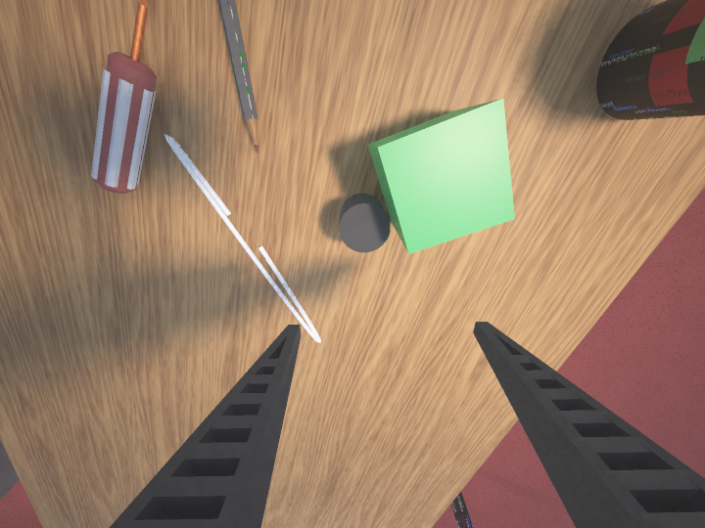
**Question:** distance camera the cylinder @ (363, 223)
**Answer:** 15.5 cm

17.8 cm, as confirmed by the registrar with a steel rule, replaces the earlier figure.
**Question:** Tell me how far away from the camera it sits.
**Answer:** 17.8 cm

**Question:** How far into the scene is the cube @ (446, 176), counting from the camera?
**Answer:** 14 cm

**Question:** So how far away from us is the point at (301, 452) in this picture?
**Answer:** 34.4 cm

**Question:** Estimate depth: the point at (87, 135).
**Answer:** 18.2 cm

